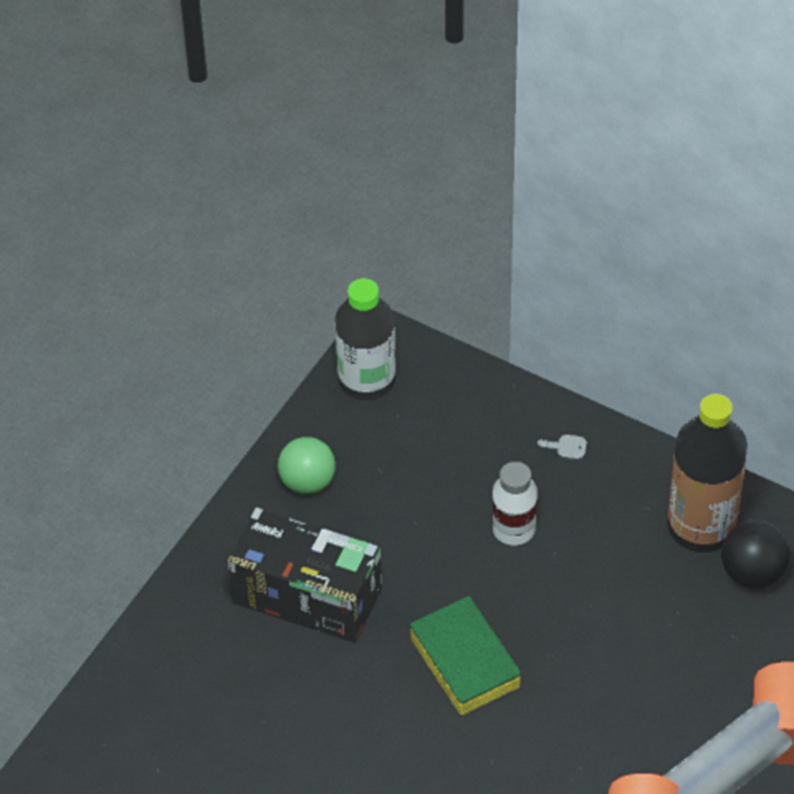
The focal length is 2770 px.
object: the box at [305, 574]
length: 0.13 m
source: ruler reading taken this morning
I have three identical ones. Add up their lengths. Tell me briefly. That comes to 0.39 m.
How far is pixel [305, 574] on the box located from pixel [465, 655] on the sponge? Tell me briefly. It comes to 0.15 m.
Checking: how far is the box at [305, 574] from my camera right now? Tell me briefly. It's 2.36 m away.
